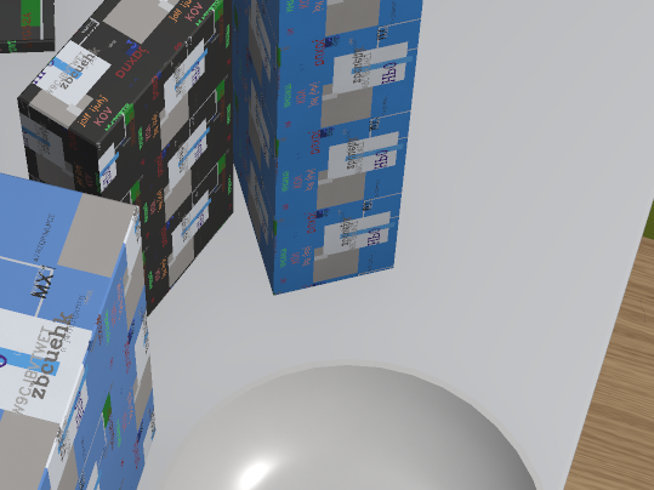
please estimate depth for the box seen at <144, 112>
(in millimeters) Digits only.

934

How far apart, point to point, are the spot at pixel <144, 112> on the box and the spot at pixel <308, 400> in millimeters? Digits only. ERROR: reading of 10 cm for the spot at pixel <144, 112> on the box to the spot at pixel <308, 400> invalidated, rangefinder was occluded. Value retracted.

165

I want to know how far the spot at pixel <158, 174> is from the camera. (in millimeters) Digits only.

984

